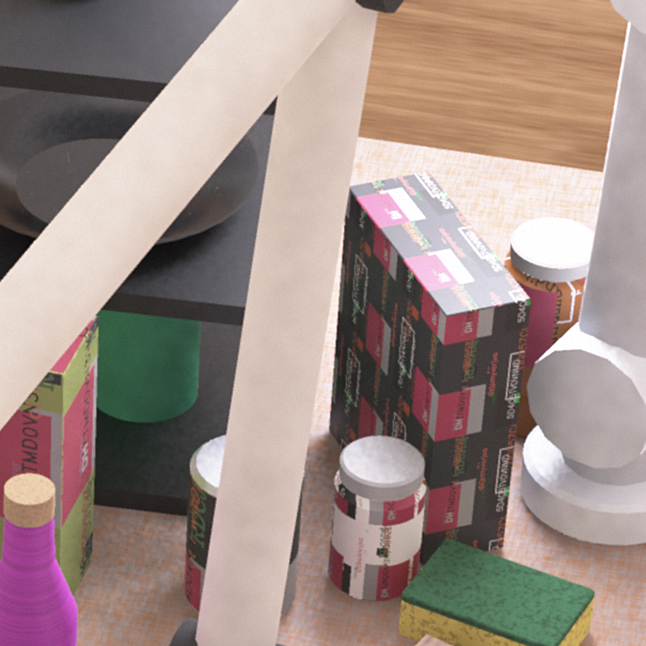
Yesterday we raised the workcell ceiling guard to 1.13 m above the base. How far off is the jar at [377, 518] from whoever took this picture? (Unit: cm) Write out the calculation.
Real size ≈ 11.0 cm
Edges: (371, 601), (384, 436)
Apparent size = √((384 − 371)² + (601 − 436)²) = 166 px
Focal length ≈ 3690 px
Distance = focal length × real size ÷ apparent size = 3690 × 11.0 ÷ 166 = 244.5 cm
